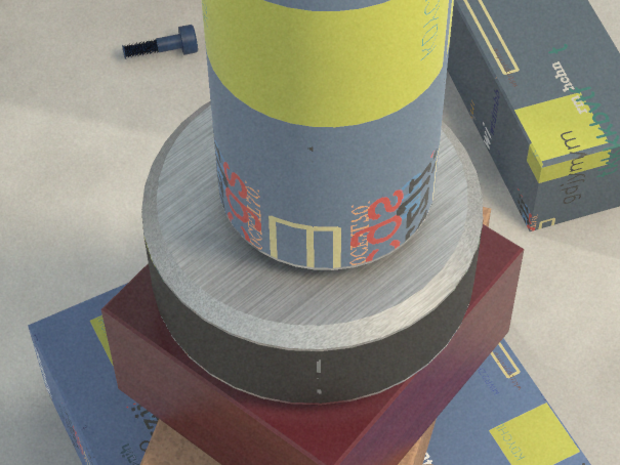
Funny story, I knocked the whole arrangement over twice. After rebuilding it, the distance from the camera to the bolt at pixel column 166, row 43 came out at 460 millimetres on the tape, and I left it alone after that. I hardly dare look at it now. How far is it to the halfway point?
230 millimetres
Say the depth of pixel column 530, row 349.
406 millimetres
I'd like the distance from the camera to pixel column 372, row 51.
231 millimetres
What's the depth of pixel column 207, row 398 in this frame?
303 millimetres
